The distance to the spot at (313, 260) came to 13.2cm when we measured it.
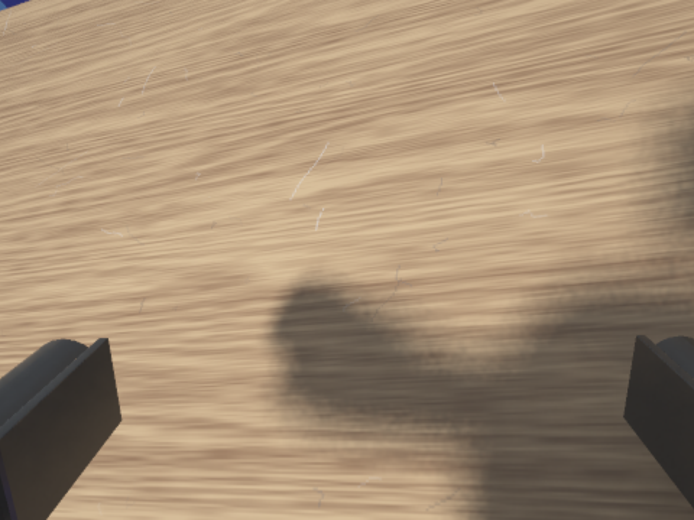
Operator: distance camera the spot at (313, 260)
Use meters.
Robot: 0.132
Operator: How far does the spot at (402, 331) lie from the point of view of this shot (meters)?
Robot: 0.112
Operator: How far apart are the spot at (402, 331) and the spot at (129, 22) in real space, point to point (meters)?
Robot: 0.215
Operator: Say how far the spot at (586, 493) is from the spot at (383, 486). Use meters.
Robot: 0.034
